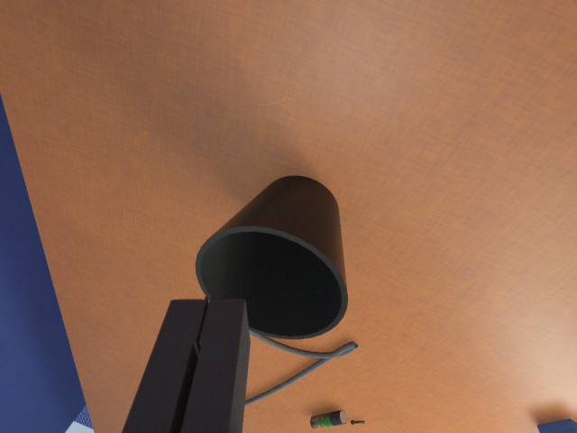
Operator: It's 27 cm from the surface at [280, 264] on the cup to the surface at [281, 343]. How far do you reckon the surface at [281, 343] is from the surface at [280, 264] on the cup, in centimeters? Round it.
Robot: 27 cm
